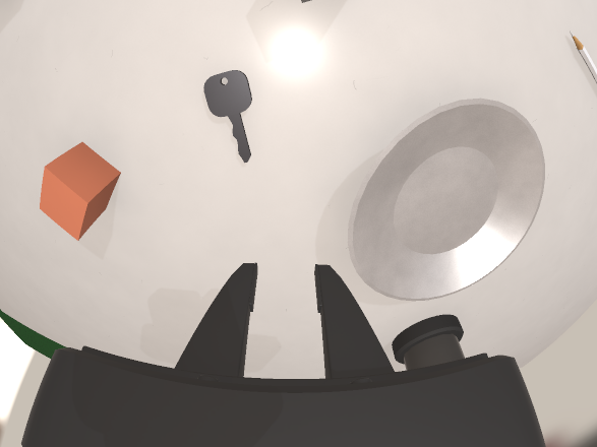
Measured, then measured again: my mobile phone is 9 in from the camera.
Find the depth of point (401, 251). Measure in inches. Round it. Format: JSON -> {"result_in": 7}
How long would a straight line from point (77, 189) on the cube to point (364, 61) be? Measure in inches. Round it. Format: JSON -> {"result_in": 7}
